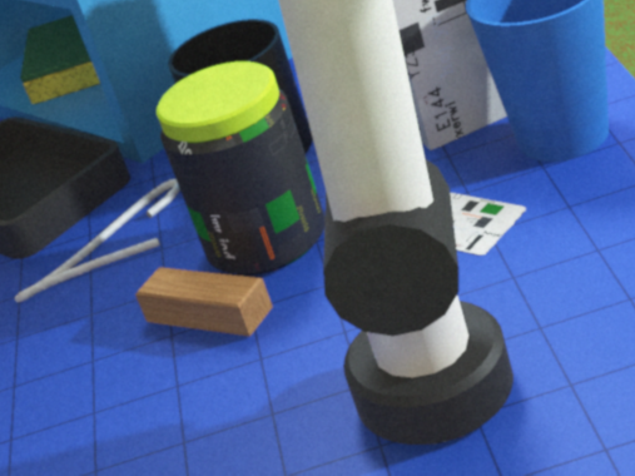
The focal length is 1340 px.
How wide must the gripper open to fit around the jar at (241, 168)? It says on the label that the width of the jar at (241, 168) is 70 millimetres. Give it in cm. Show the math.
Actual span = 7.0 cm (from the question)
Answer: 7.0 cm
